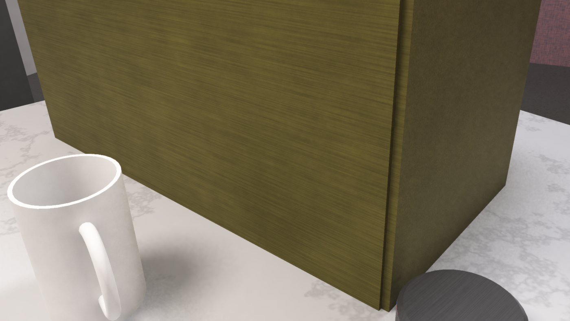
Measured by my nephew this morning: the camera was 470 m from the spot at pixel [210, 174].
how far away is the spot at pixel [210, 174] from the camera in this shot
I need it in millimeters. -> Roughly 474 mm. The 470 m figure must have the wrong number or unit.
